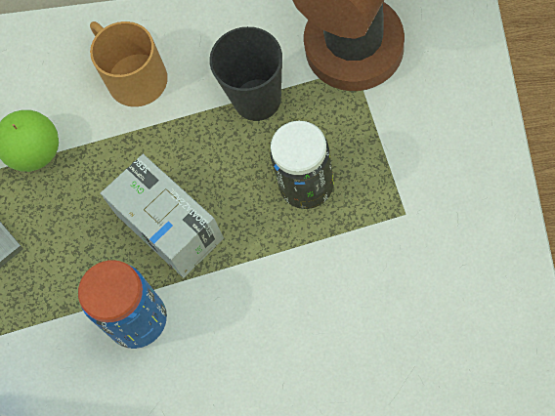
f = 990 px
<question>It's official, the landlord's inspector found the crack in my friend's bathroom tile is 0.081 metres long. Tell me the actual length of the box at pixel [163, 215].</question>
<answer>Looks like 0.141 metres.</answer>
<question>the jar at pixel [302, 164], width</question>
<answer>I'd estimate 0.066 metres.</answer>
